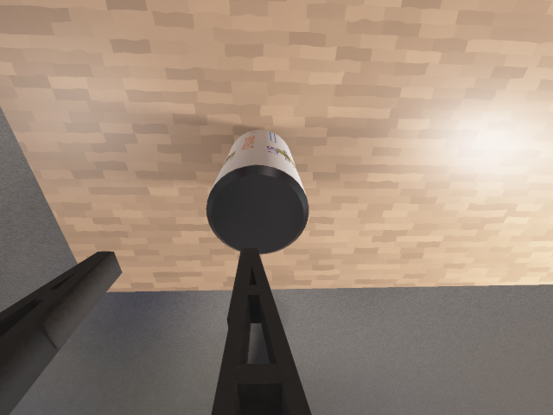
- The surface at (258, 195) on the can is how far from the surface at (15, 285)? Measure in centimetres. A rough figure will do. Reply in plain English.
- The distance is about 224 cm.
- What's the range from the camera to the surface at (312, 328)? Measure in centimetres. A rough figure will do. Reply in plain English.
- Roughly 188 cm from the viewpoint.
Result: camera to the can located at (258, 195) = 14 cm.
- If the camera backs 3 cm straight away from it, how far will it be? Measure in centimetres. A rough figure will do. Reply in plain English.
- Going by the figure you gave, it's 17 cm.
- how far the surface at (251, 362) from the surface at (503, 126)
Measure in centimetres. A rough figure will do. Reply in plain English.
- 237 cm
